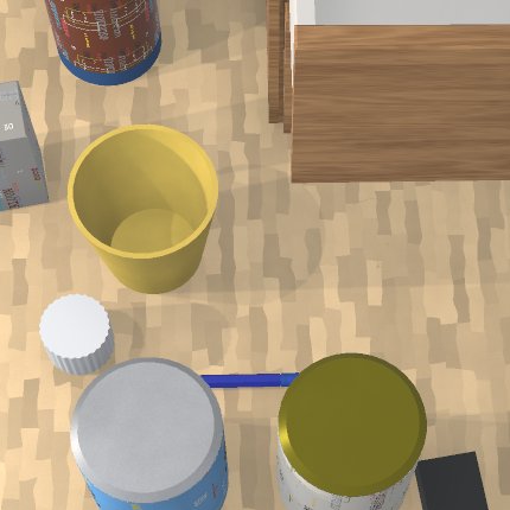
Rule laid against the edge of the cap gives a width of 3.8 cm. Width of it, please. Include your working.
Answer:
Real span = 3.8 cm (as stated)
So the width is 3.8 cm.
